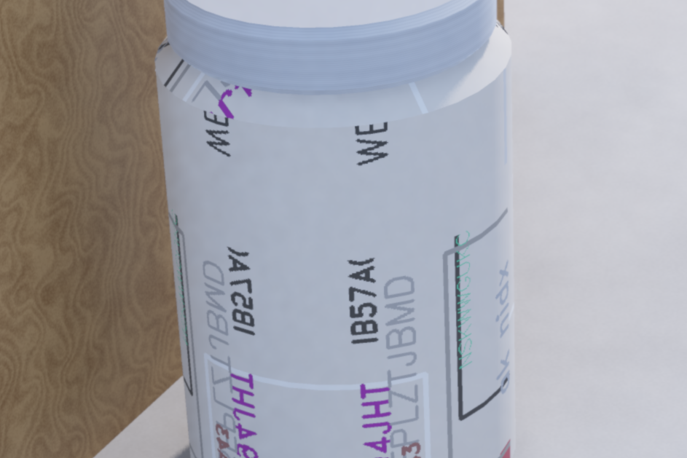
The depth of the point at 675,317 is 0.617 meters.
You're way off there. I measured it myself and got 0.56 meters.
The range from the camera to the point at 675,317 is 0.56 meters.
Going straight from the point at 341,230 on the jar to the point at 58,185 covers 0.071 meters.
